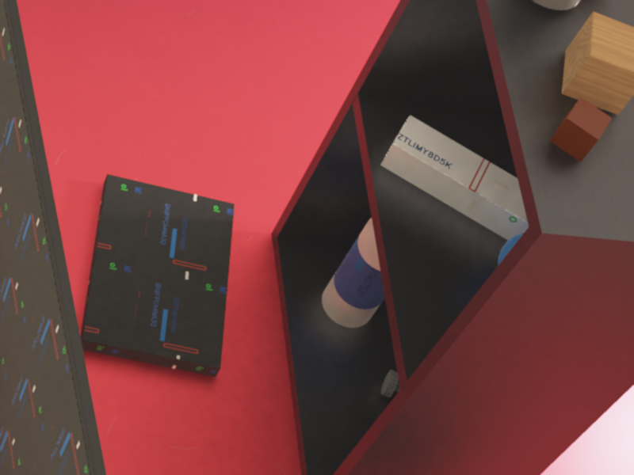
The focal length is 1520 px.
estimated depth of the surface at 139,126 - 175cm
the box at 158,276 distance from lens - 162cm
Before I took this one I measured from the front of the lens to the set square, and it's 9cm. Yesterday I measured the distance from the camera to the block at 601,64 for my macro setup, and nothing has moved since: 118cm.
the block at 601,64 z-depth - 118cm
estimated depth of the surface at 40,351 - 112cm
